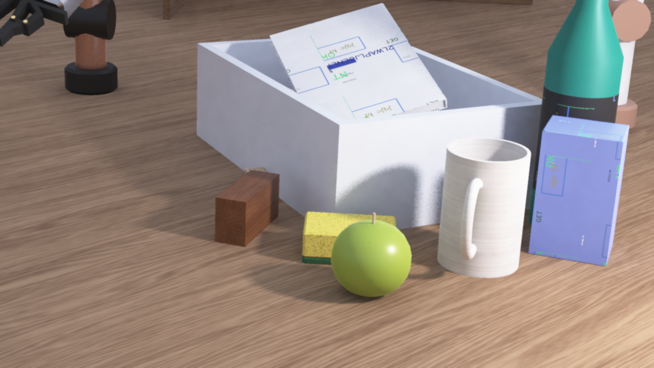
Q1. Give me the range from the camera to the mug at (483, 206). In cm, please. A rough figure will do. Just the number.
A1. 104

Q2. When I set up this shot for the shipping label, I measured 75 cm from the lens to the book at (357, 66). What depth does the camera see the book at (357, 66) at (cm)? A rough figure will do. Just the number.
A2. 75

